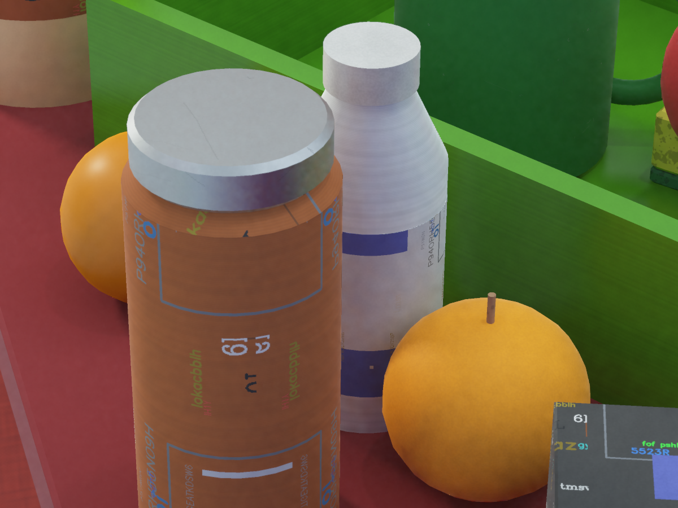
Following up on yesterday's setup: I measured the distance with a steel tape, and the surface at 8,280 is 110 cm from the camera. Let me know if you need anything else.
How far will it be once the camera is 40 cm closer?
70 cm.
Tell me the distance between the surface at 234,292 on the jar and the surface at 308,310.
3.4 cm.
